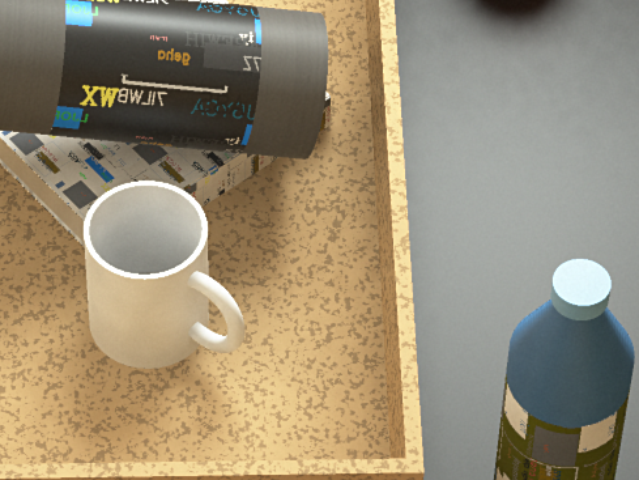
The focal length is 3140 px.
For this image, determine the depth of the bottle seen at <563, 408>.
about 1.65 meters
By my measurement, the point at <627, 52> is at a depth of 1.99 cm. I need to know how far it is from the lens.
It looks closer to 1.99 meters, so I'd double-check that 1.99 cm.
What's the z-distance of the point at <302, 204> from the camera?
about 1.91 meters
